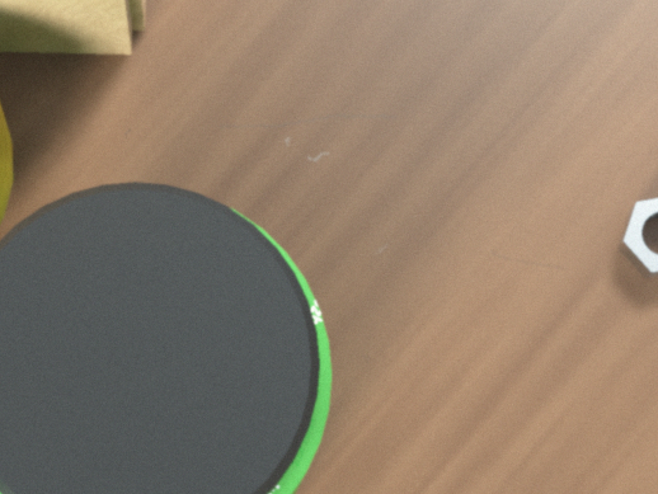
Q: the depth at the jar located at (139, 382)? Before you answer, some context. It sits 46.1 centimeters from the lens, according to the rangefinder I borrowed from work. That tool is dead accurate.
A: 46.1 centimeters
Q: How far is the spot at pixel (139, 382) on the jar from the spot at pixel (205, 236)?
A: 3.3 centimeters
